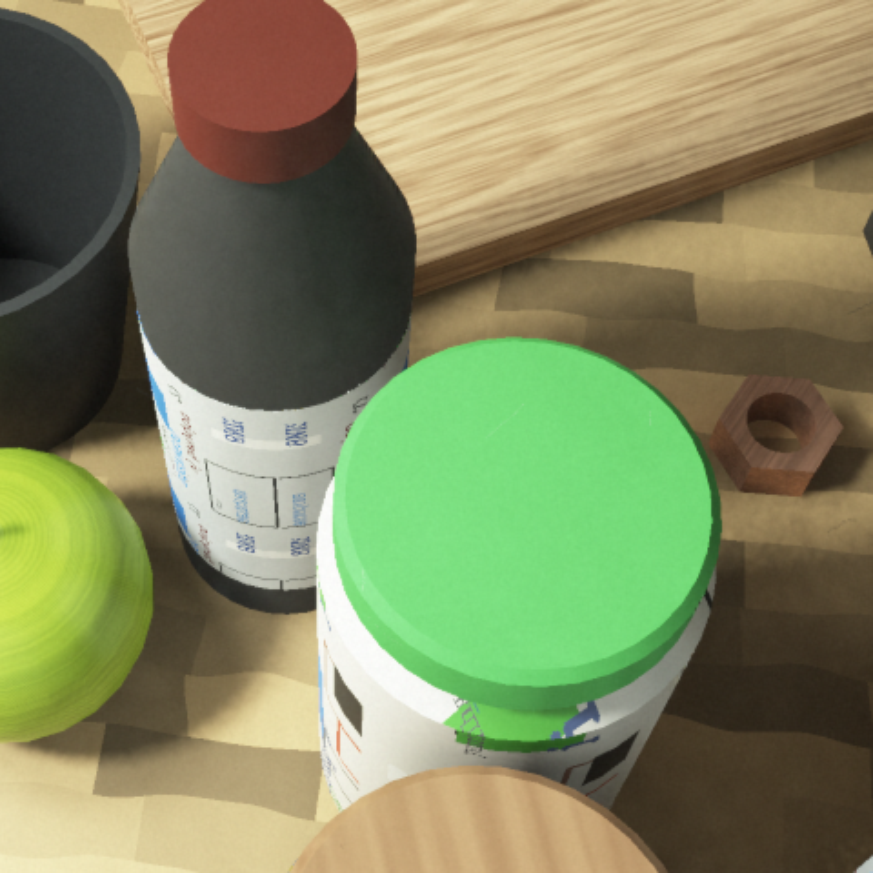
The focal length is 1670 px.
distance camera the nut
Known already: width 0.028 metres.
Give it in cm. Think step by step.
Real span ≈ 2.8 cm (your figure)
Opposite edges: (727, 404), (818, 464)
Apparent span = √((818 - 727)² + (464 - 404)²) = 109 px
Distance from the camera = focal length · real span / apparent span = 1670 · 2.8 / 109 = 42.9 cm
